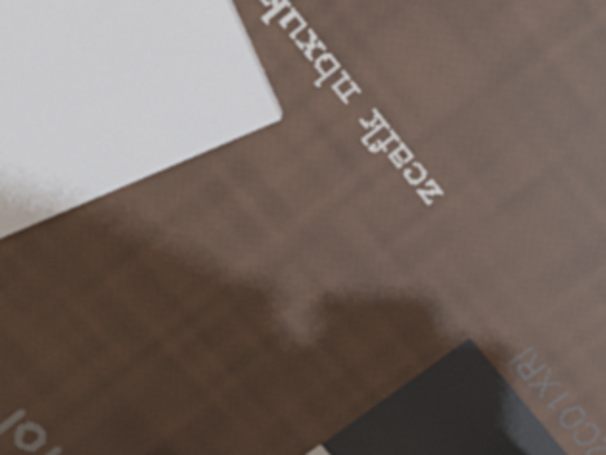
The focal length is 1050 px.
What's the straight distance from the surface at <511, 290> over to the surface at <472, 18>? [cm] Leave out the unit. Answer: 3.3
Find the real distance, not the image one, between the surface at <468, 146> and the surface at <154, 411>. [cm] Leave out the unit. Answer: 5.1
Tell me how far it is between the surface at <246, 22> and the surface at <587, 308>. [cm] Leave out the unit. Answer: 5.3
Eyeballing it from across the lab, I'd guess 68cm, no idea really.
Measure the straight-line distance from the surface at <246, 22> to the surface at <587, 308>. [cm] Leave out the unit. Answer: 5.3
